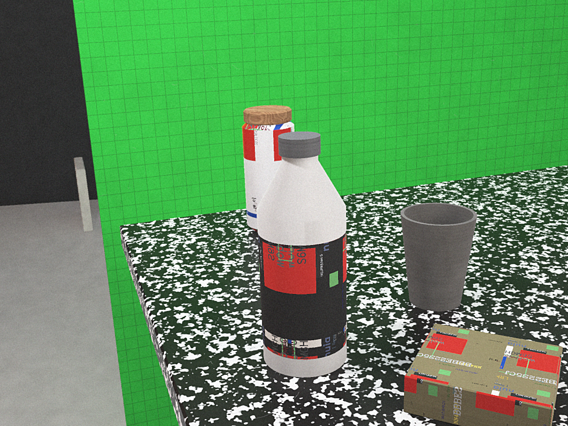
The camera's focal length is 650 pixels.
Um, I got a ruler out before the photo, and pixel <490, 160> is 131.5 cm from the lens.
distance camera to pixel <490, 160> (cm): 131.5
